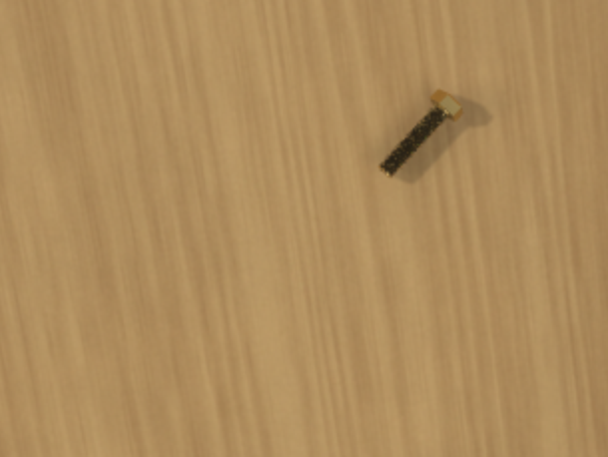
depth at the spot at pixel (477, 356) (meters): 0.24
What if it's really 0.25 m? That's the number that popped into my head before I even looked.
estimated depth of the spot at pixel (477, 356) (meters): 0.24
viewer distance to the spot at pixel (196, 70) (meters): 0.22
